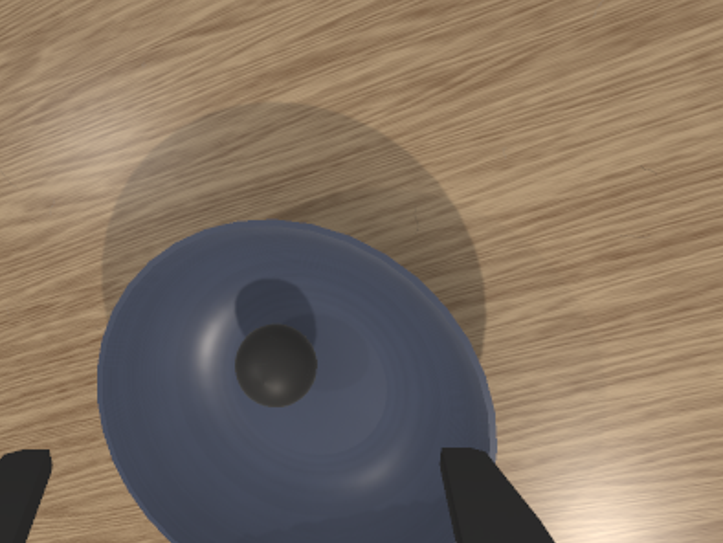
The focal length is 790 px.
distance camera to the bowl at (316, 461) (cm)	41.8
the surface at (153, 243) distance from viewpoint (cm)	40.7
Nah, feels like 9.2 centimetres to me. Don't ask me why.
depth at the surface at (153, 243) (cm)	40.7
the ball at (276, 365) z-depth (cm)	36.4
